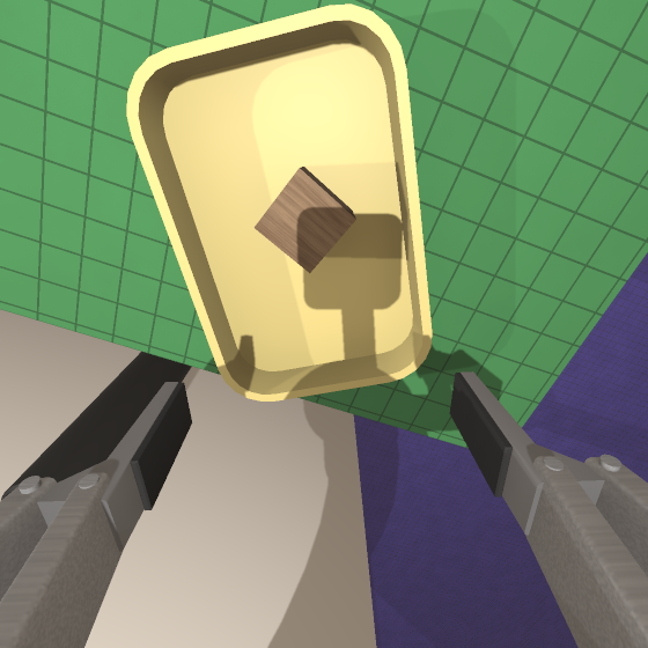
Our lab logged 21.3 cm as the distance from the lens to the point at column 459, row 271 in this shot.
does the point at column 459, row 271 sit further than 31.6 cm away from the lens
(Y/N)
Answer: N
